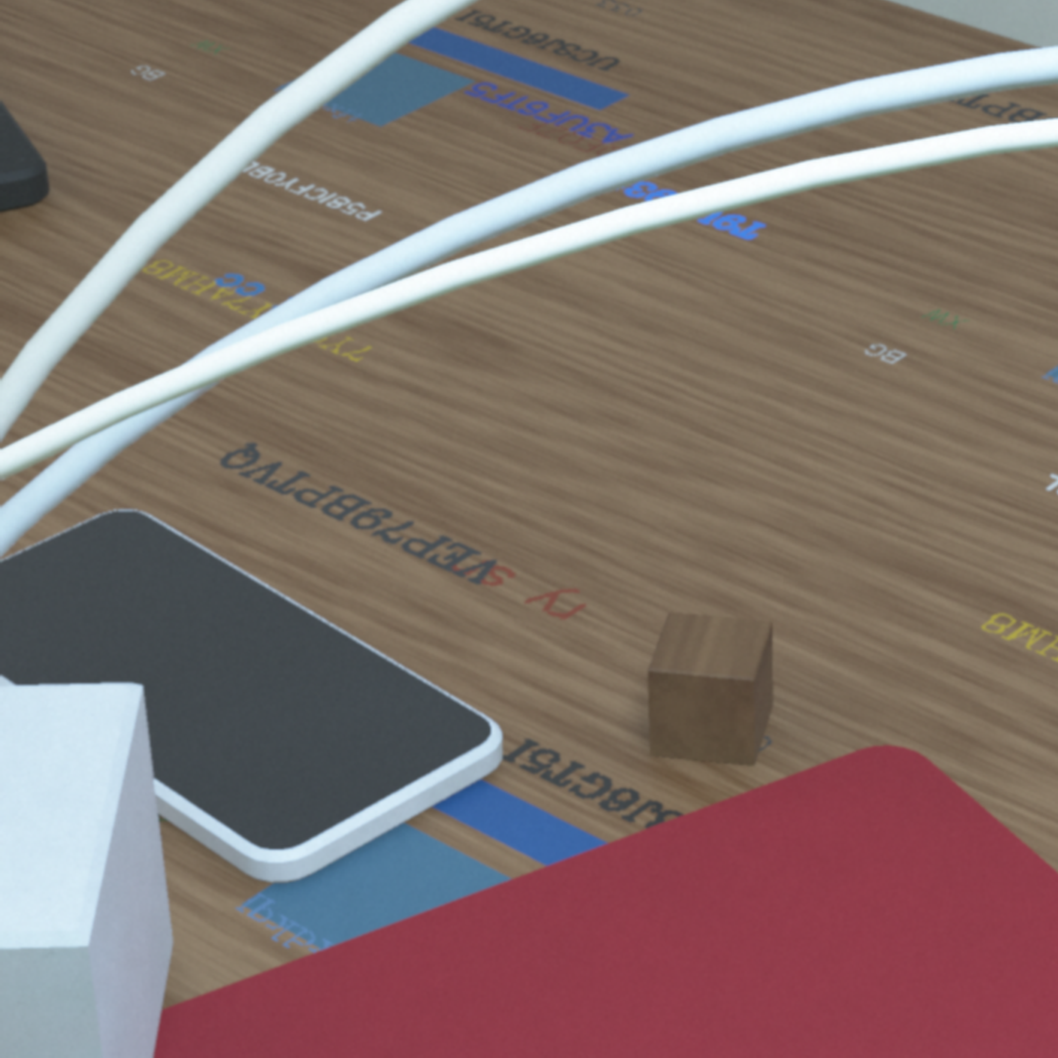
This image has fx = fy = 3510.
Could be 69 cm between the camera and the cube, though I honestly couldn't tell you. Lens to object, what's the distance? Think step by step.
Physical span: about 2.8 cm
Endpoints: (649, 683), (771, 694)
Span in pixels = sqrt((771 - 649)^2 + (694 - 683)^2) = 122 px
Distance from the camera = focal length * physical span / span in pixels = 3510 * 2.8 / 122 = 80.6 cm
